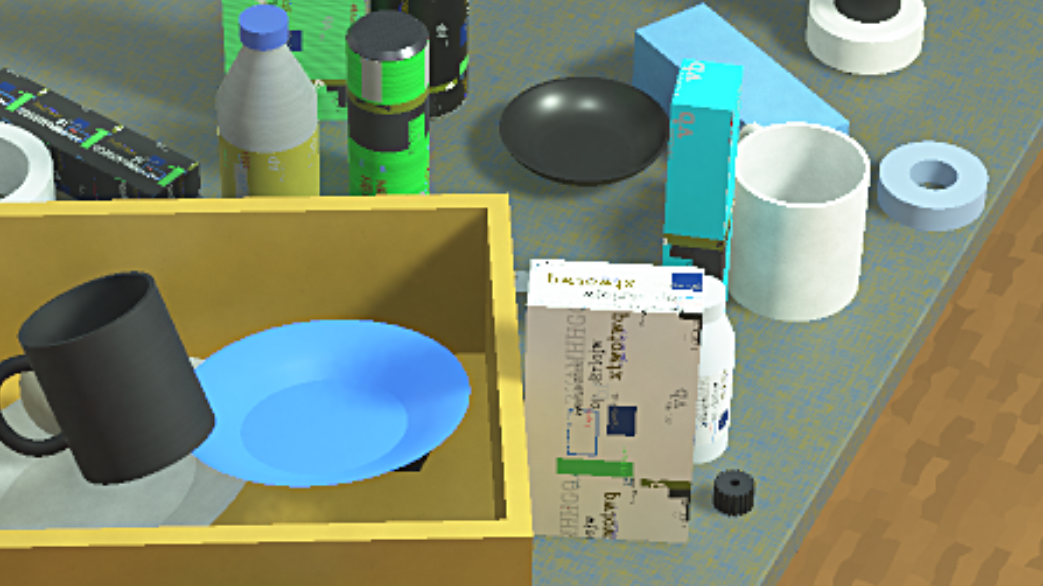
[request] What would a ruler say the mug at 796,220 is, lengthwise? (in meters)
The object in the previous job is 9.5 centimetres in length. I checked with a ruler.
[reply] 0.13 m.
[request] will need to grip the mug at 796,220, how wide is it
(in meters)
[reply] 0.08 m.
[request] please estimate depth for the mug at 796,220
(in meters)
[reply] 2.16 m.
